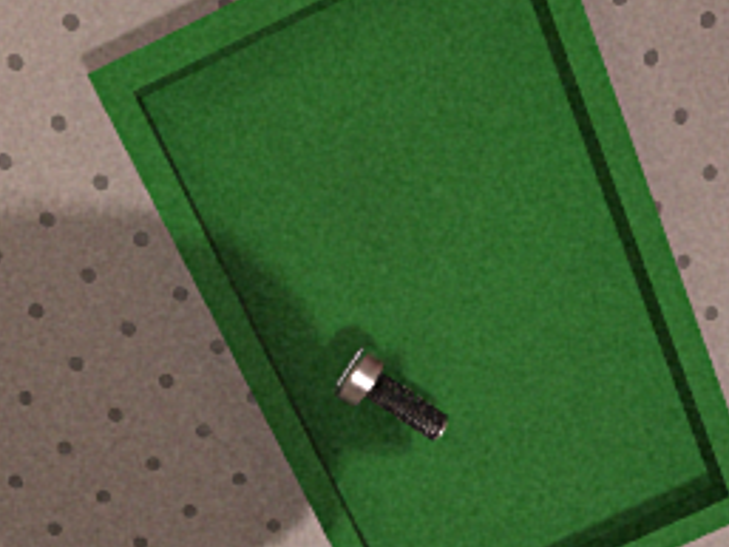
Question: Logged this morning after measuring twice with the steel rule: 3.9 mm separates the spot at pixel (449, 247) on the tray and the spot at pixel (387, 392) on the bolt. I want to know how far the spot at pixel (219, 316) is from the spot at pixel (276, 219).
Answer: Straight line: 2.7 centimeters.

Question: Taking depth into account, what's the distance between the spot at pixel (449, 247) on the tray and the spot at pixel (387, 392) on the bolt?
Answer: I think there's been a mix-up: it looks like 3.9 centimeters, not 3.9 mm.

